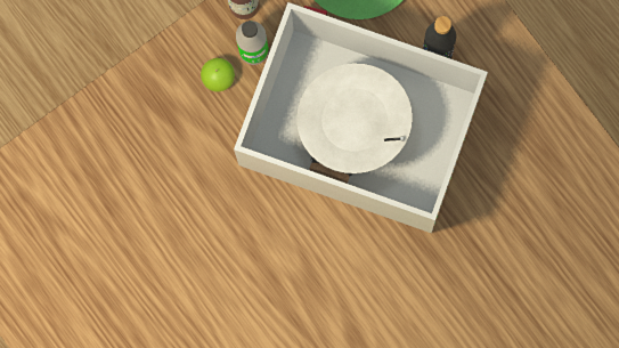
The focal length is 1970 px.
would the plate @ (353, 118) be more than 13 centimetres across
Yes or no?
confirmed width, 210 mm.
yes
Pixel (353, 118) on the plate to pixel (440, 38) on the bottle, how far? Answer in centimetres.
22 centimetres
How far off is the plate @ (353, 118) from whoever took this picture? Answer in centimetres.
366 centimetres
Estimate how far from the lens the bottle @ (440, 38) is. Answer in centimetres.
359 centimetres
